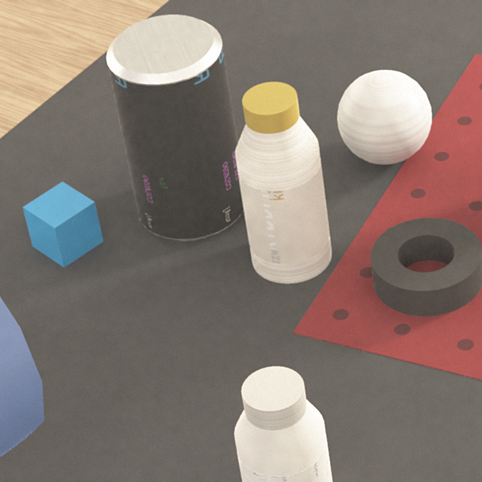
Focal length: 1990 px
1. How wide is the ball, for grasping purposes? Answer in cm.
around 5.6 centimeters
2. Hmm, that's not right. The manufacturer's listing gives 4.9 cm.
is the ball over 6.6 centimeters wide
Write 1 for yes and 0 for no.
0
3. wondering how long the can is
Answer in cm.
around 11.7 centimeters
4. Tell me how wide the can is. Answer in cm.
around 5.7 centimeters
